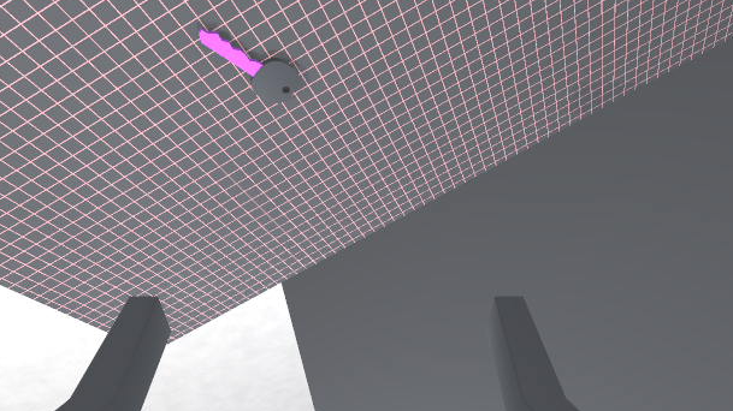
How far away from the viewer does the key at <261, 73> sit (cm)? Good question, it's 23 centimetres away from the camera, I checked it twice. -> 23
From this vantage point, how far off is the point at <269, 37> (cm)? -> 22.2
